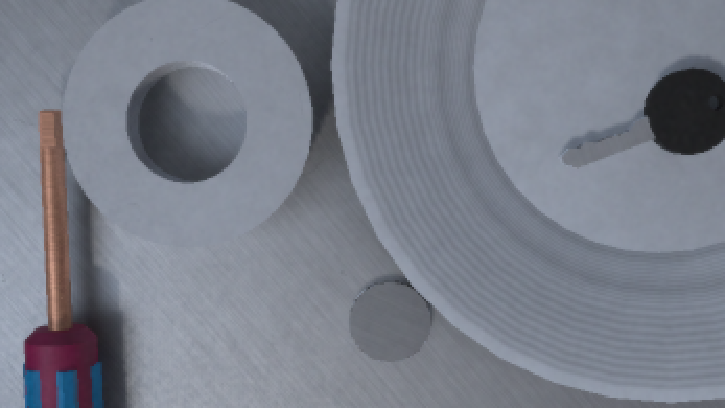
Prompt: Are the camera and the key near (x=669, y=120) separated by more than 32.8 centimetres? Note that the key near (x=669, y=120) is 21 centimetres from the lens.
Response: No.

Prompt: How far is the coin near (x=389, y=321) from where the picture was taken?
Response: Roughly 21.3 centimetres.

